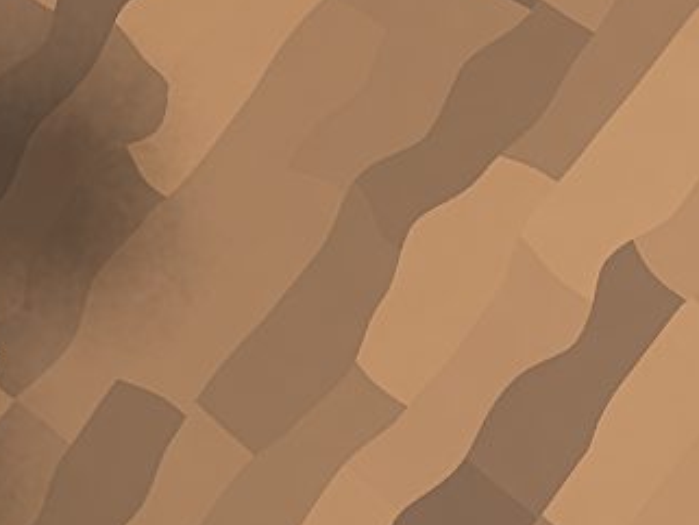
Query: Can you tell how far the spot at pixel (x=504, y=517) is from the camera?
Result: around 13.8 cm
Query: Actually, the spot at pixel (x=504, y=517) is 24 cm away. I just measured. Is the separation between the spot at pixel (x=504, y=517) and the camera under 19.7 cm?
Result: no
